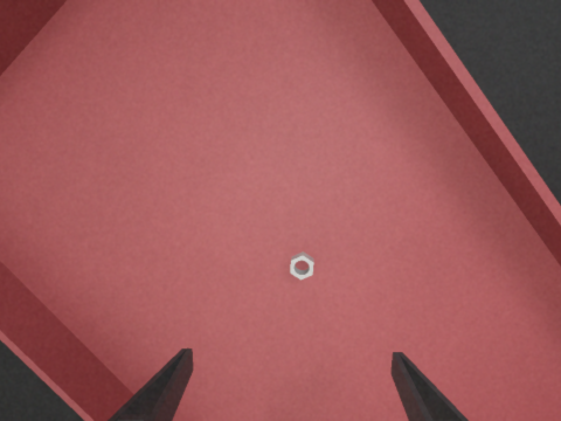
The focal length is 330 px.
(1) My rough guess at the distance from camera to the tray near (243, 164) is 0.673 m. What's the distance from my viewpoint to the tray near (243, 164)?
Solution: The distance between the lens and the tray near (243, 164) is 0.138 m.
